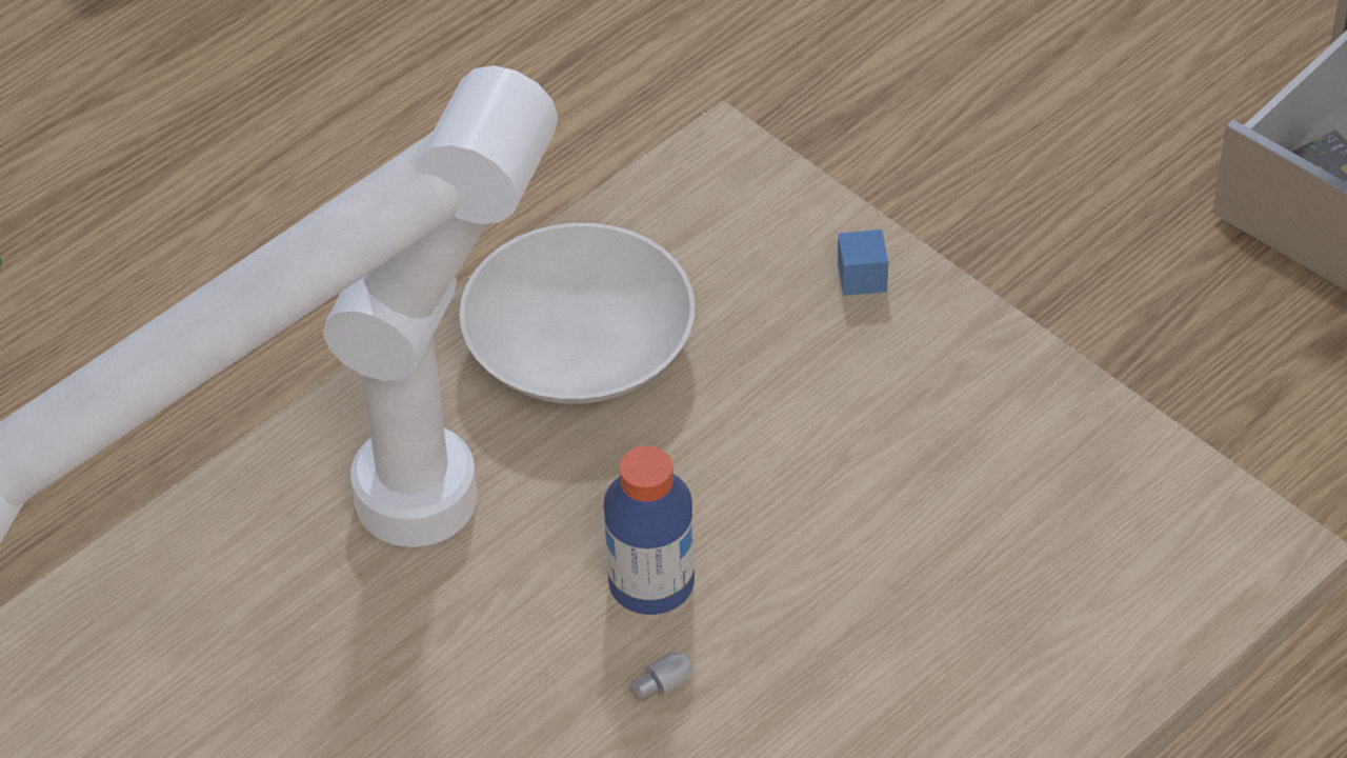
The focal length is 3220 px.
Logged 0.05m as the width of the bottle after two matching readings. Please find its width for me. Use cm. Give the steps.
Real size: about 5.0 cm (your figure)
No estimate is needed, so the answer is 5.0 cm.
